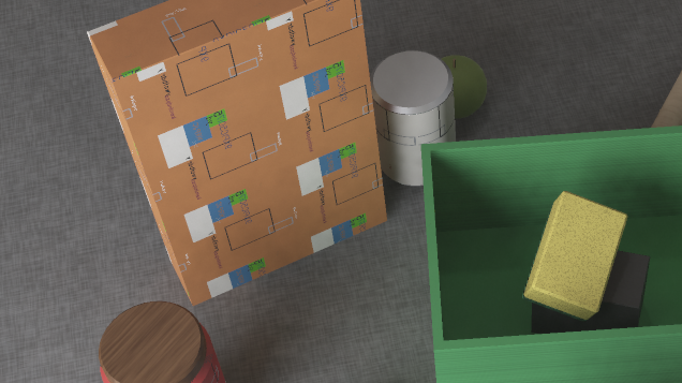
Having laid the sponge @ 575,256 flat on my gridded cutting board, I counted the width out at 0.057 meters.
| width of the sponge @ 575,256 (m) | 0.057 |
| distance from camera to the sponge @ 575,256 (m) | 1.003 |
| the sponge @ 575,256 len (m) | 0.087 |
